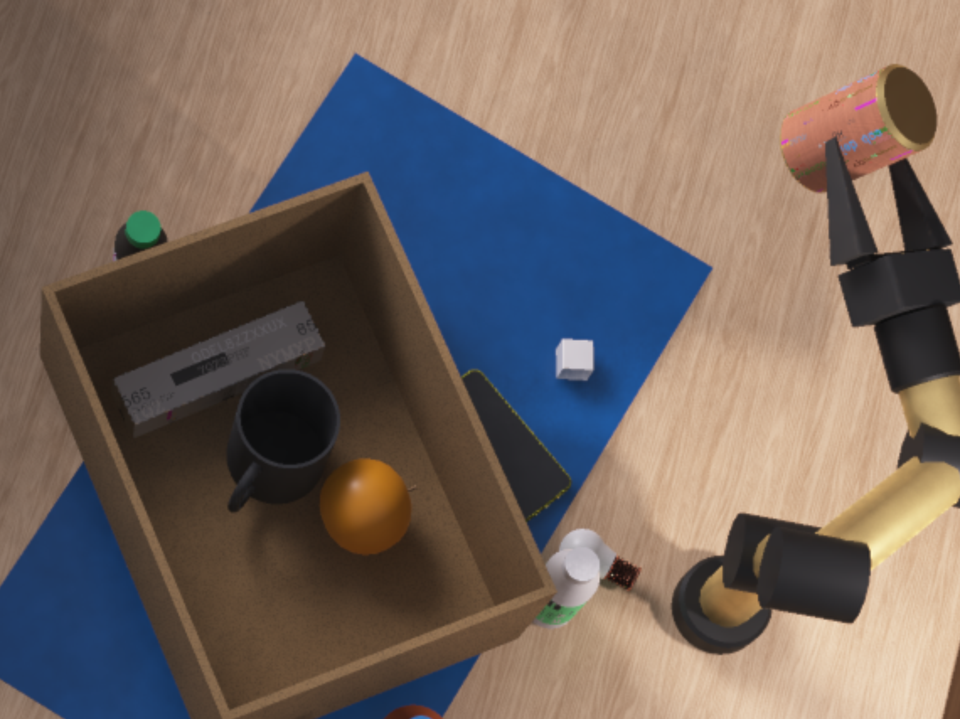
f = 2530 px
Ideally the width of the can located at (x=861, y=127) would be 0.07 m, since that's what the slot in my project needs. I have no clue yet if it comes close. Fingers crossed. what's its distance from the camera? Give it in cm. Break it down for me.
Physical size ≈ 7.1 cm
Endpoints: (840, 88), (876, 168)
Size in the image = √((876 - 840)² + (168 - 88)²) = 88 px
Depth = focal length · physical size / size in the image = 2530 · 7.1 / 88 = 204.1 cm
